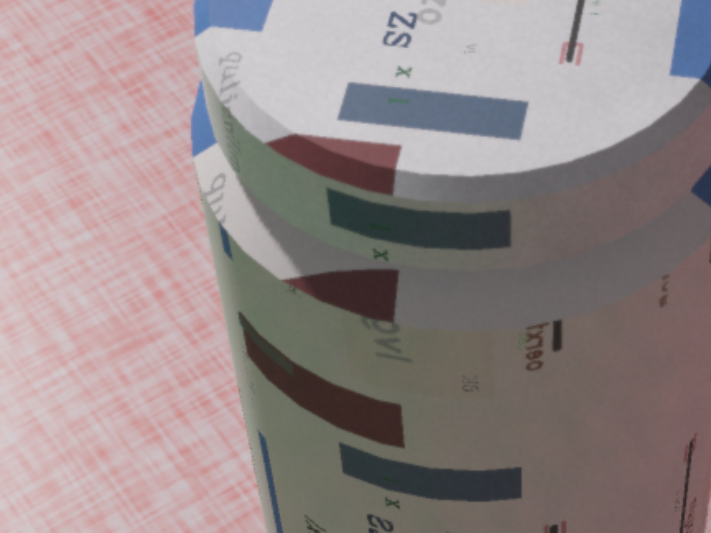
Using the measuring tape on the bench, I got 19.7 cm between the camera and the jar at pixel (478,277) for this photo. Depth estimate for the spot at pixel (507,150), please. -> ~18.8 cm
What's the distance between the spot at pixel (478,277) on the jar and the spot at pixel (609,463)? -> ~3.6 cm
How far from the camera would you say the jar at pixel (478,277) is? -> 19.7 cm
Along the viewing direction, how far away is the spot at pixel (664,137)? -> ~19 cm
